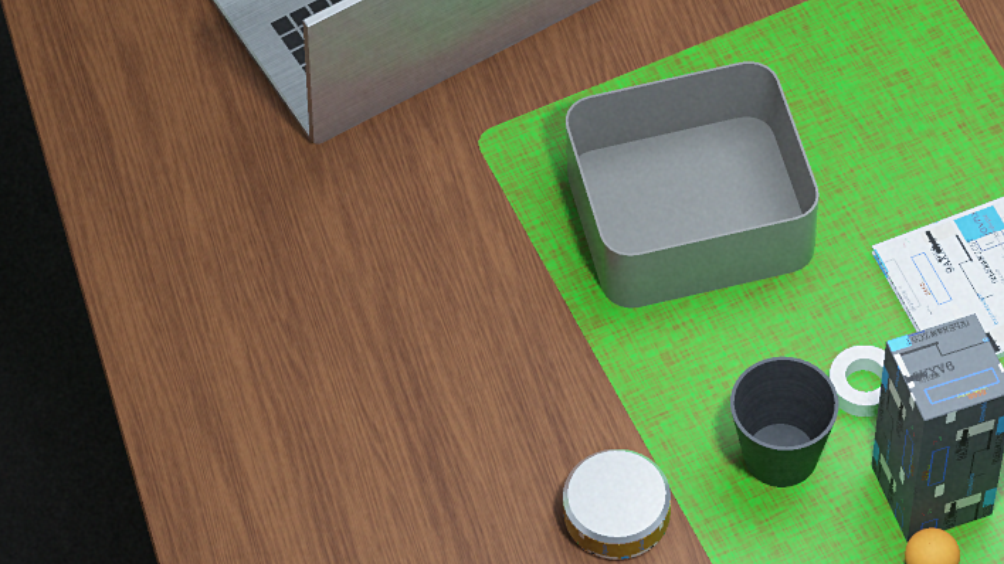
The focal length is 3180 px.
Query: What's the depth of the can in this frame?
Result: roughly 2.51m
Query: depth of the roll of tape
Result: roughly 2.59m
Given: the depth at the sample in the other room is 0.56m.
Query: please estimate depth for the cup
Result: roughly 2.57m
